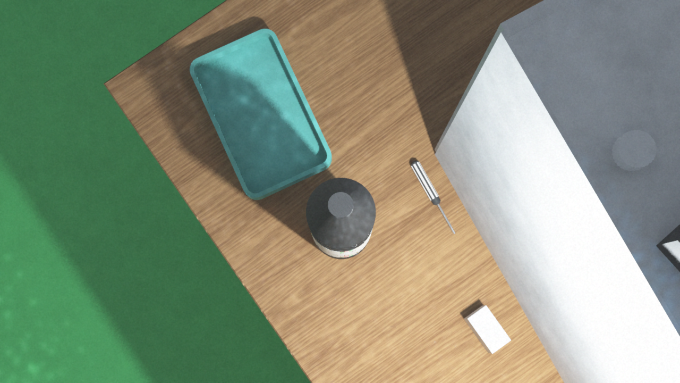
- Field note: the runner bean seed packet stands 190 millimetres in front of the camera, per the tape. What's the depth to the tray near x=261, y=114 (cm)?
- 145.1 centimeters
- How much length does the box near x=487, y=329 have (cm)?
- 6.3 centimeters
